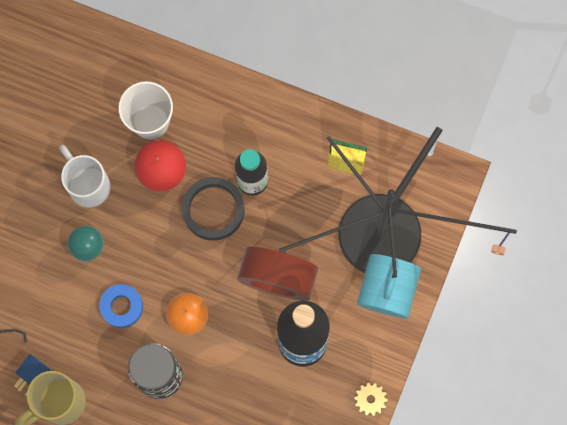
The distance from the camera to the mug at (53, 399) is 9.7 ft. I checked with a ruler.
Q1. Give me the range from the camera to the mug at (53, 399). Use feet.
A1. 9.7 ft from the camera.

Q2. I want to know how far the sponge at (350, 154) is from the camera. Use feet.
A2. It's 9.4 ft away.

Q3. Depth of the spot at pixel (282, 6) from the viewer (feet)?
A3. Depth: 14.2 ft.

